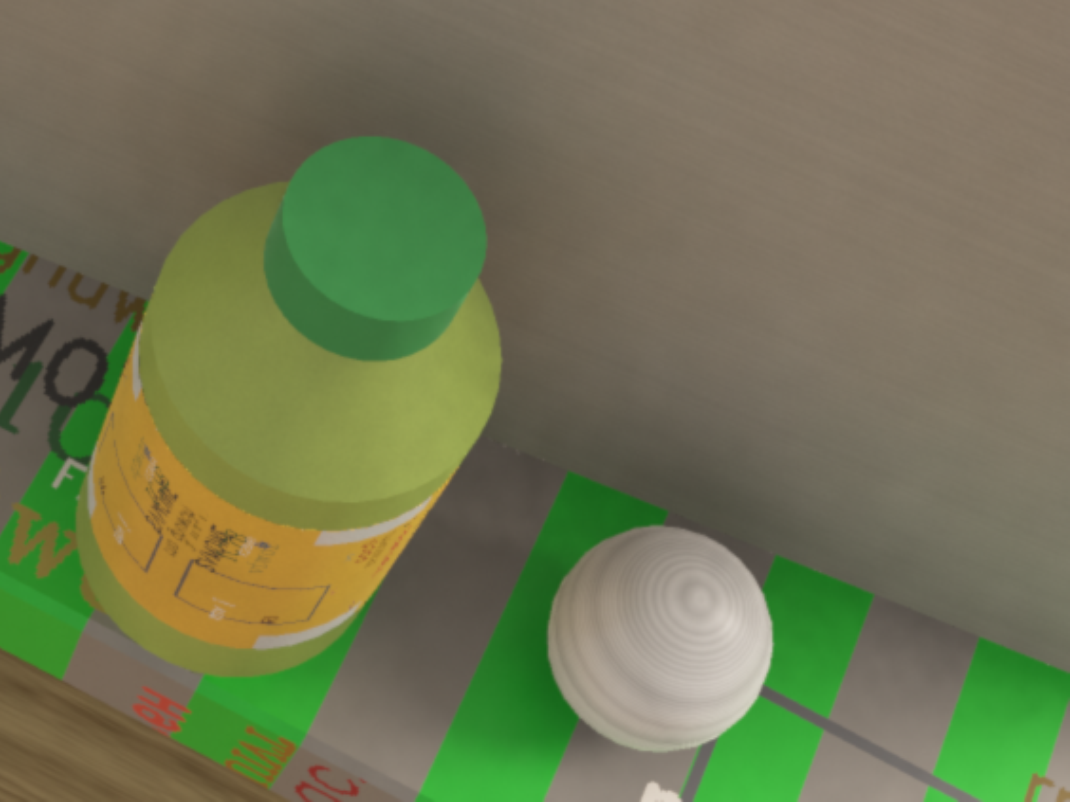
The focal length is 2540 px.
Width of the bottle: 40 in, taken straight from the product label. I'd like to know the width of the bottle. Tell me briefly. It looks closer to 2.1 in, so I'd double-check that 40 in.
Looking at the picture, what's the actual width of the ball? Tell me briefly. 1.5 in wide.
